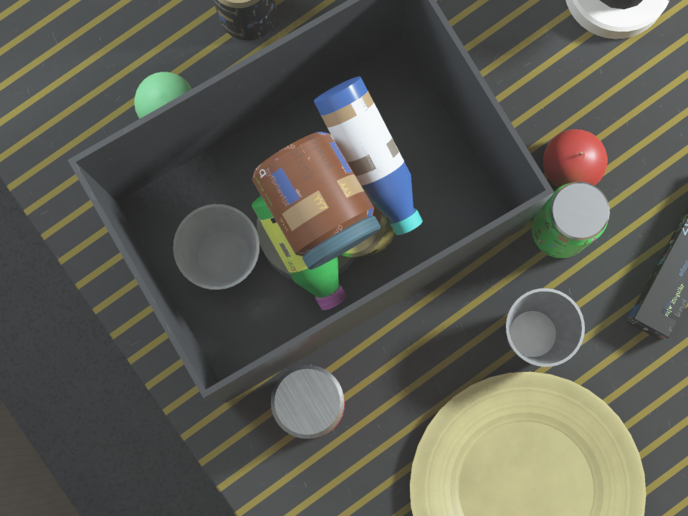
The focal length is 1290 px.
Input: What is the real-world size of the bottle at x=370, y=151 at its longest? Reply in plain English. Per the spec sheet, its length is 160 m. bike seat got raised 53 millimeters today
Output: Roughly 160 millimeters. The 160 m figure must have the wrong number or unit.
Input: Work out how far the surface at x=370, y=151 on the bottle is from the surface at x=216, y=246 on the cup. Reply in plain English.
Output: Roughly 260 millimeters.
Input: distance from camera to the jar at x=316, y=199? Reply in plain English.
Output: 1197 millimeters from the camera.
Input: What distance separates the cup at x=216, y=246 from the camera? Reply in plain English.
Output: Estimated at 1420 millimeters.
